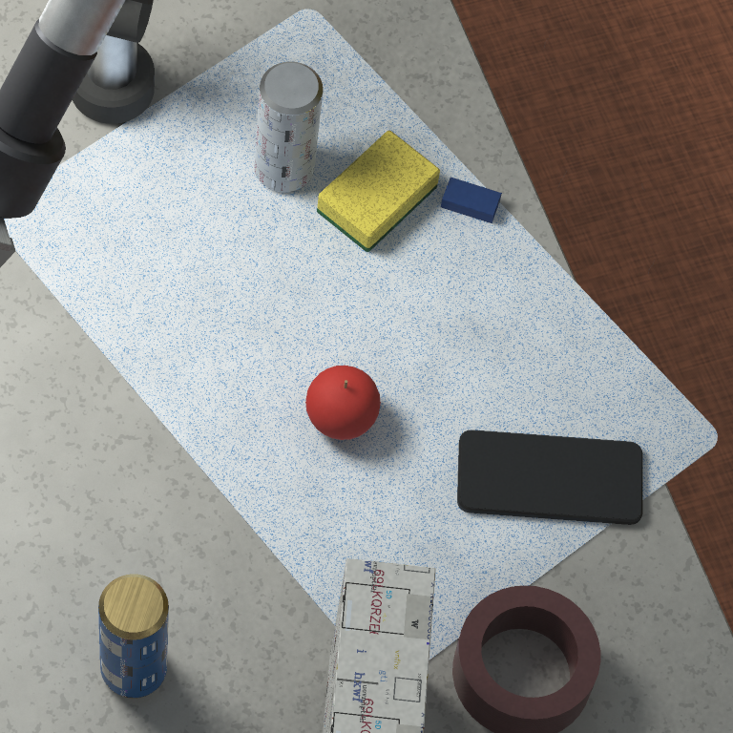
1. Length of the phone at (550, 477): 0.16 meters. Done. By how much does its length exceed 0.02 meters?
0.14 meters
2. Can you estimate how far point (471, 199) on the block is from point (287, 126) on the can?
0.2 meters
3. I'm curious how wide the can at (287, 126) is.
0.06 meters
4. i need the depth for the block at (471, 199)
2.53 meters
